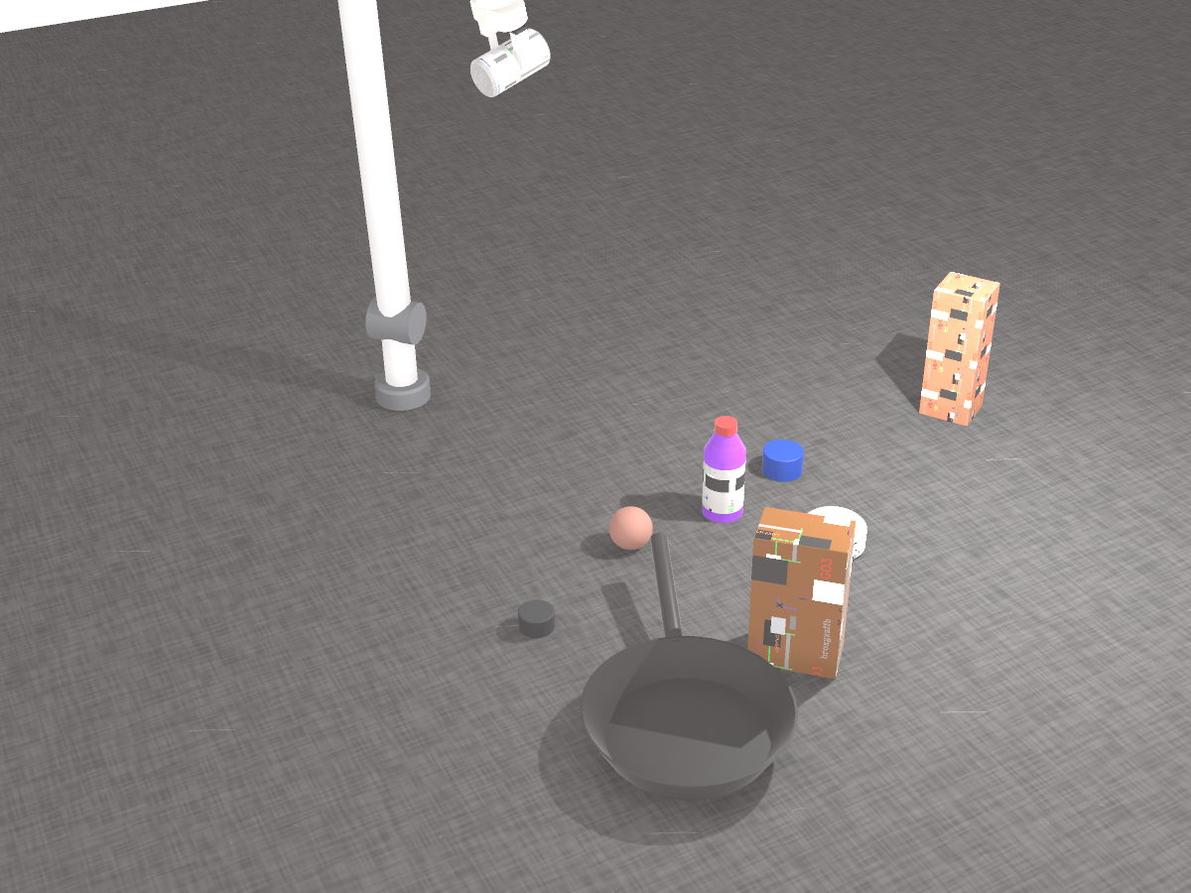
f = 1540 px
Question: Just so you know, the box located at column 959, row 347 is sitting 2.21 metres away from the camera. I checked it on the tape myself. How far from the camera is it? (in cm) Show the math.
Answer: Distance = 221.0 cm, as given
Answer: 221.0 cm
